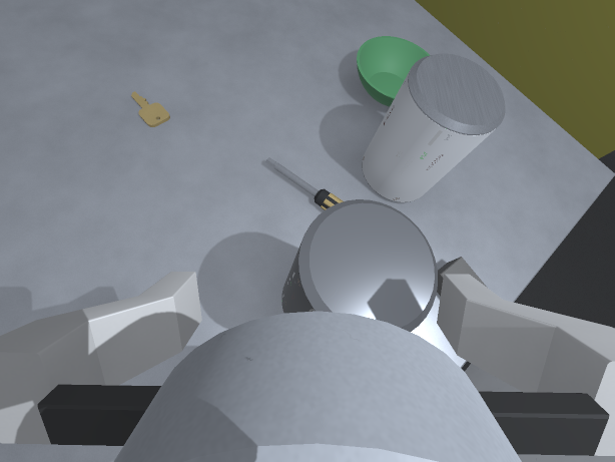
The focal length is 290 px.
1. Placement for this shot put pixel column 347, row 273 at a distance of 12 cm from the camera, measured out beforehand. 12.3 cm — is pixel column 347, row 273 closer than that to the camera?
yes
